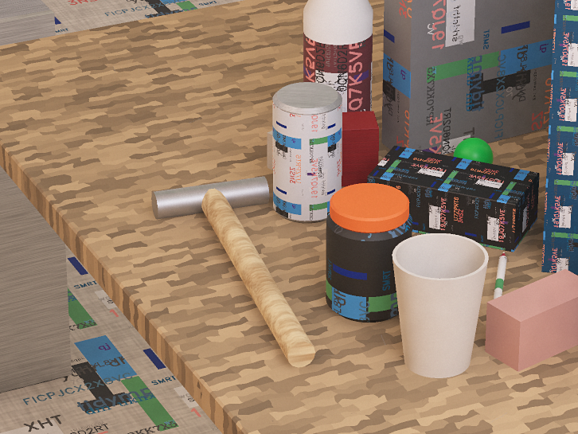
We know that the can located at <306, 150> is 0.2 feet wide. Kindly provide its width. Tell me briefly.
Edge to edge, the can located at <306, 150> spans 0.2 feet.
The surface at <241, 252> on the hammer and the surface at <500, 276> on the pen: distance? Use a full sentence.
The 3D distance between the surface at <241, 252> on the hammer and the surface at <500, 276> on the pen comes to 0.7 feet.
